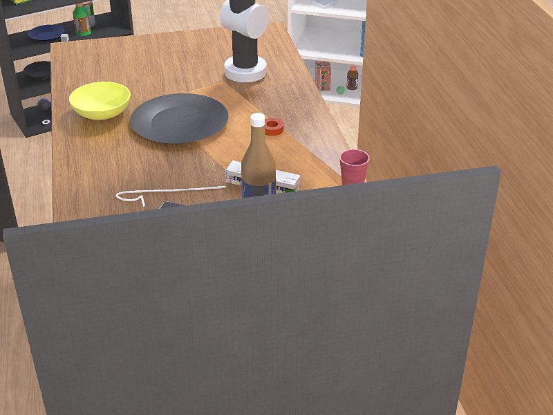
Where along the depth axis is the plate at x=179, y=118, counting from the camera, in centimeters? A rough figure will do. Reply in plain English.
Approximately 236 centimetres.

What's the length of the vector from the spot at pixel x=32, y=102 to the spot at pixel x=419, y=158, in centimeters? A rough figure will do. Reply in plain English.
Approximately 211 centimetres.

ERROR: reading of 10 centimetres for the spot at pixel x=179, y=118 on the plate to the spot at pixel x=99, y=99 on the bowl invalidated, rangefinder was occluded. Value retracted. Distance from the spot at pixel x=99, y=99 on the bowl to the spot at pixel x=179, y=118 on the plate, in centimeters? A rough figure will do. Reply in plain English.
Estimated: 25 centimetres.

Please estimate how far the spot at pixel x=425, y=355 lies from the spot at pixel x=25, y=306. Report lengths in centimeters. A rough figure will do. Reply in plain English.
74 centimetres

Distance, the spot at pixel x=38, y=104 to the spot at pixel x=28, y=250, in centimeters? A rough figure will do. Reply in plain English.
Estimated: 272 centimetres.

